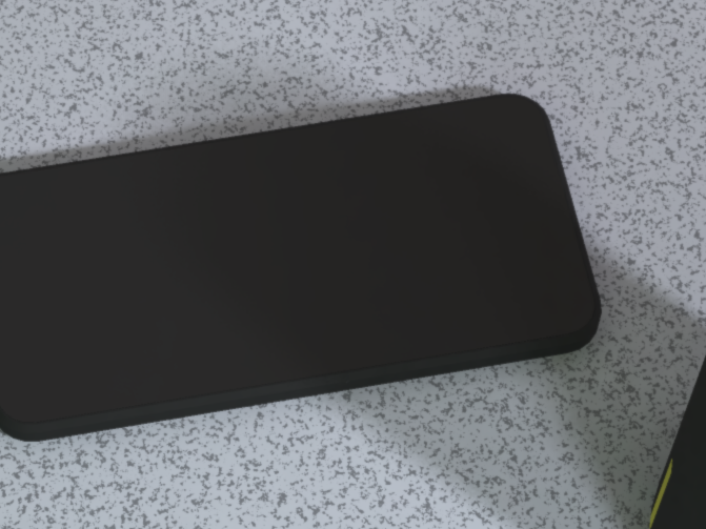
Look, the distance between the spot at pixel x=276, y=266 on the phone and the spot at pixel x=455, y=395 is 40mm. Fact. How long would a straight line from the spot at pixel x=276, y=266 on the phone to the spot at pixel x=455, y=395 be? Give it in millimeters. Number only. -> 40
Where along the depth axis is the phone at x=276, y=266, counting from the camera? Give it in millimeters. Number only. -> 444
